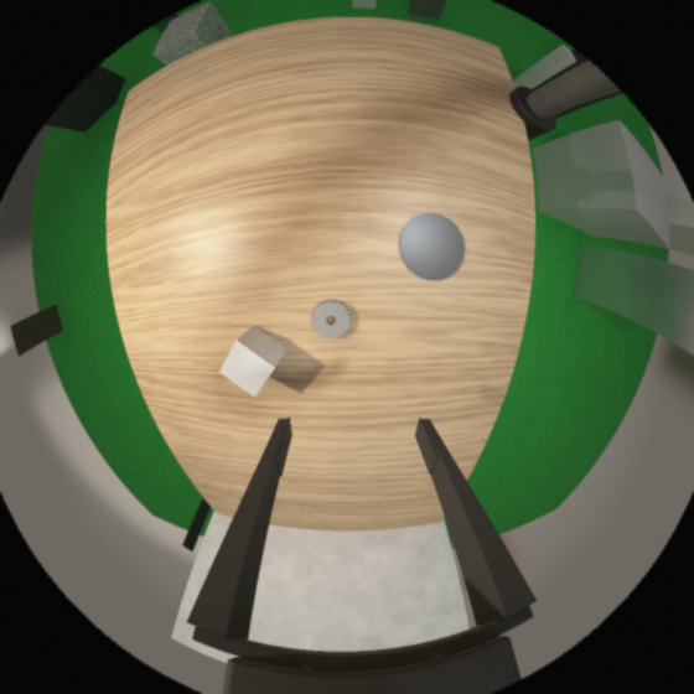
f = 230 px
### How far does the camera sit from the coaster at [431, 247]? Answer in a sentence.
The camera is 25 centimetres from the coaster at [431, 247].

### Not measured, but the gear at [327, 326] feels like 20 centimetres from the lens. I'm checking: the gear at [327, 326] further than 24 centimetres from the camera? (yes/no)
yes

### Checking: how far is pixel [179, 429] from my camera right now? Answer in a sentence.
I'd estimate 38 centimetres.

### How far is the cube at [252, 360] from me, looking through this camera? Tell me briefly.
Depth: 25 centimetres.

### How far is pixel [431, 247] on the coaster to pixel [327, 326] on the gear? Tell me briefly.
About 16 centimetres.

